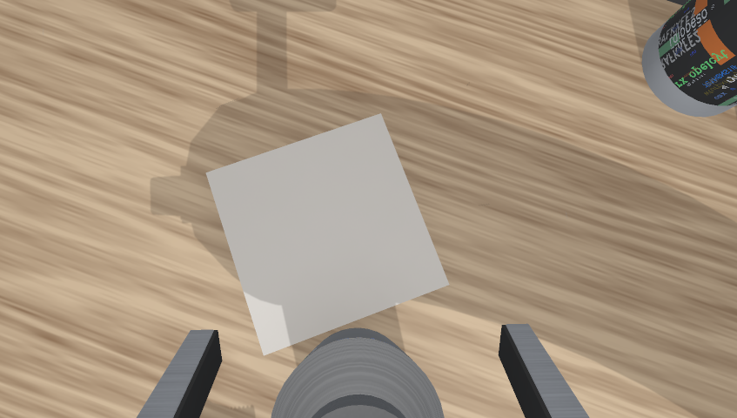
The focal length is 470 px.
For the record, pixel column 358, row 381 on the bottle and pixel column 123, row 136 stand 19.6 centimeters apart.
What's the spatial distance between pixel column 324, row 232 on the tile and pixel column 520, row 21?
A straight line from pixel column 324, row 232 on the tile to pixel column 520, row 21 would be 16.4 centimeters long.

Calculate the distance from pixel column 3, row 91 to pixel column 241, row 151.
The distance from pixel column 3, row 91 to pixel column 241, row 151 is 13.2 centimeters.

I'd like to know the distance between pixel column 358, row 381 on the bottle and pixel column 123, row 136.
The direct distance between pixel column 358, row 381 on the bottle and pixel column 123, row 136 works out to 19.6 centimeters.

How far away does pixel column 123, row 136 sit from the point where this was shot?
The distance between the lens and pixel column 123, row 136 is 24.9 centimeters.

